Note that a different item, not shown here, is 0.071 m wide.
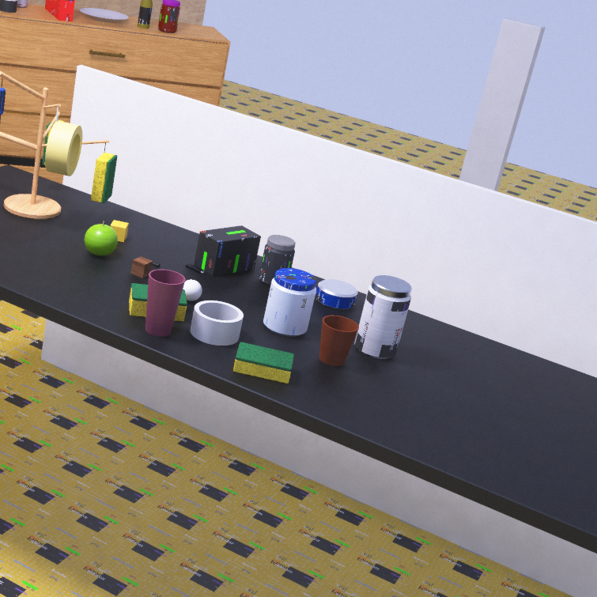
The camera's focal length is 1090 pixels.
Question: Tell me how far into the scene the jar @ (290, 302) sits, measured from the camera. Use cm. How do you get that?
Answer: Actual size ≈ 8.4 cm
Edge pixels: (268, 297), (311, 306)
Size in the image = √((311 - 268)² + (306 - 297)²) = 44 px
Depth = focal length · actual size / size in the image = 1090 · 8.4 / 44 = 208.1 cm
